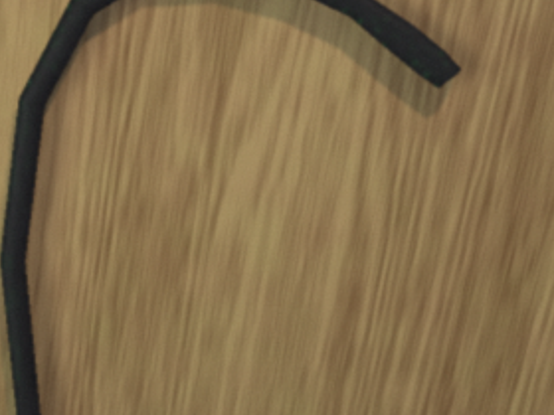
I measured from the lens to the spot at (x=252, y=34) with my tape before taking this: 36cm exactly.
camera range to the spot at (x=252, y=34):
36cm
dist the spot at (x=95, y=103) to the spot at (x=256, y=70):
5.5cm
